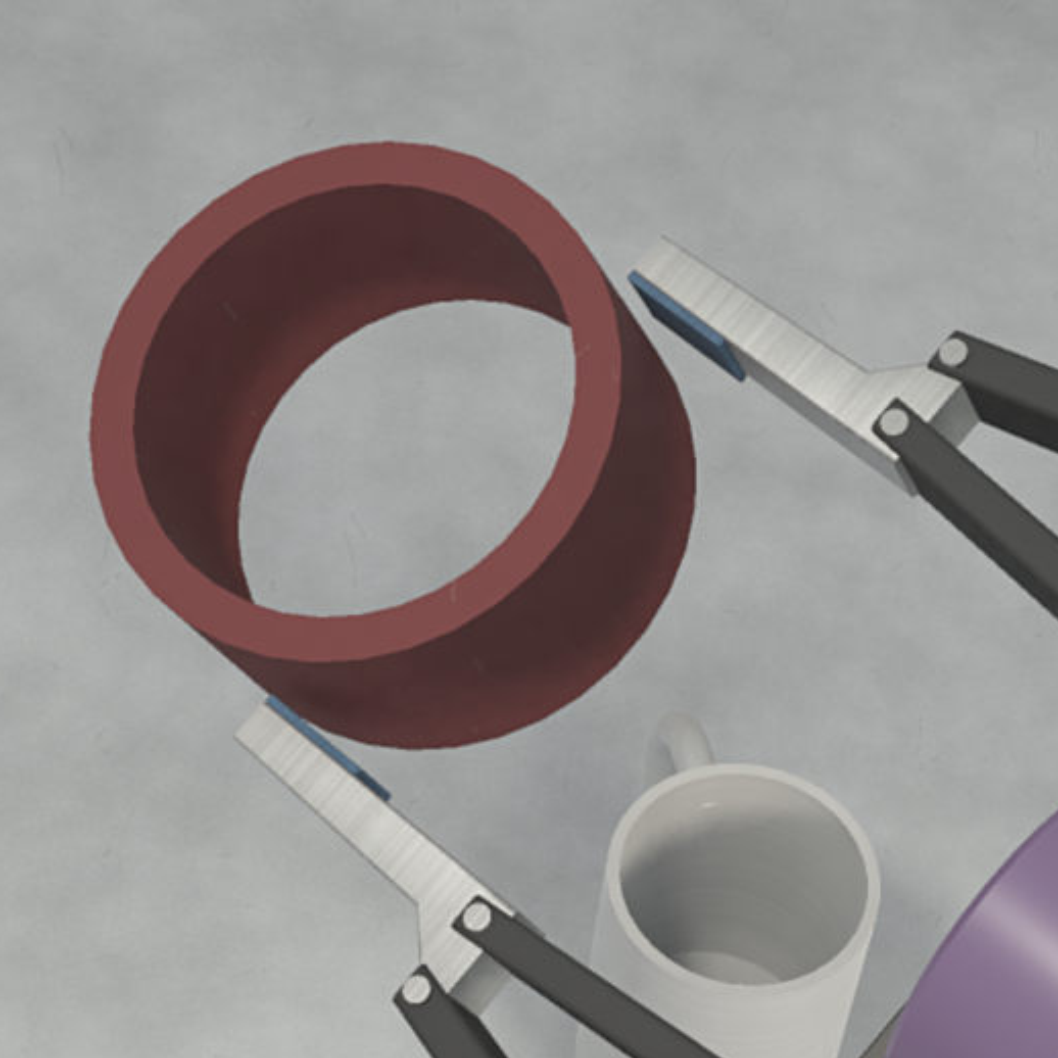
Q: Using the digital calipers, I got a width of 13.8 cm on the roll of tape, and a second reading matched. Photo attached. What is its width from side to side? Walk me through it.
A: Actual size = 13.8 cm, as given
No estimate is needed, so the answer is 13.8 cm.
